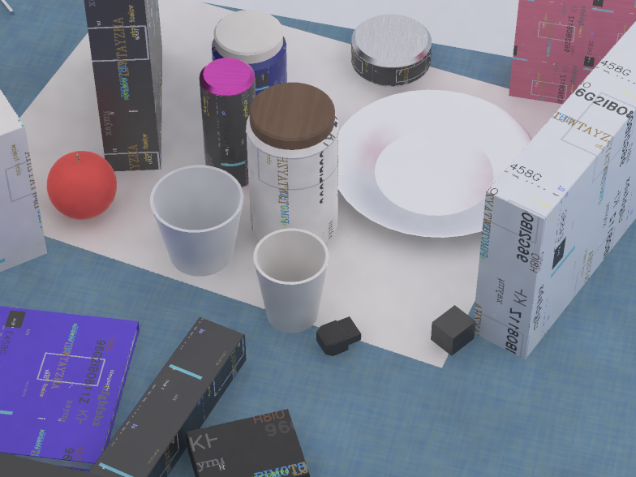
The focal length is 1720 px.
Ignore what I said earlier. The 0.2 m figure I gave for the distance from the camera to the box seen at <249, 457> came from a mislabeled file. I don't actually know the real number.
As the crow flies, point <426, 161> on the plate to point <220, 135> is 0.2 m.
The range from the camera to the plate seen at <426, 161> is 1.7 m.
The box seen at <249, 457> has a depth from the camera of 1.5 m.
